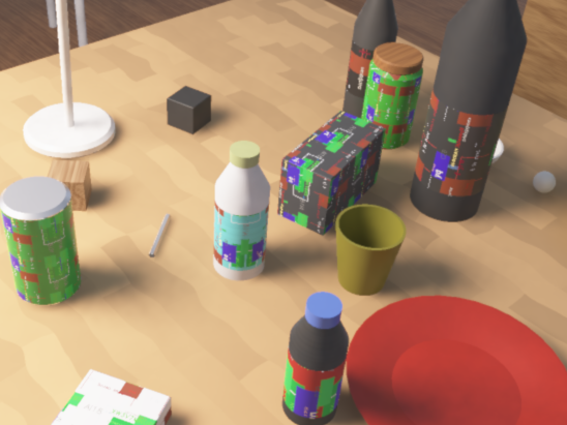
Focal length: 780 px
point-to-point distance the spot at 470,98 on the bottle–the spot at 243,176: 26.9 cm
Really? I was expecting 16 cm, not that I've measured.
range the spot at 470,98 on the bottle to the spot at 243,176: 26.9 cm
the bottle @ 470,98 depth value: 84.8 cm
